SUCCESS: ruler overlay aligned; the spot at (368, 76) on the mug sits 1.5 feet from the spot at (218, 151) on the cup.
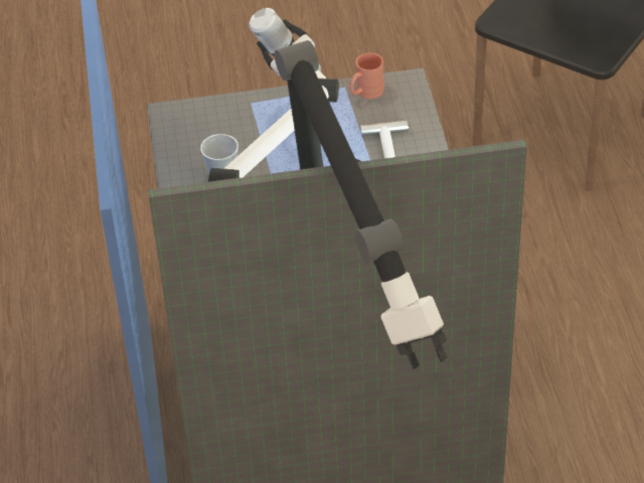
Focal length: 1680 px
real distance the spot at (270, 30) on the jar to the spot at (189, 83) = 5.6 feet
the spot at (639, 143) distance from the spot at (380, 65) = 5 feet
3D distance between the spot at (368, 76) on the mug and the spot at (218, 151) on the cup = 1.5 feet
